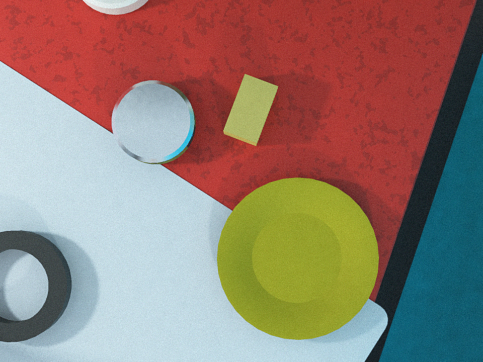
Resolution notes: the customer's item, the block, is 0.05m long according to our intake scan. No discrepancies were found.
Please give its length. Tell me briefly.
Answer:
0.05m end to end.
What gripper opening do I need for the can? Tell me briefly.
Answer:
0.066m wide.
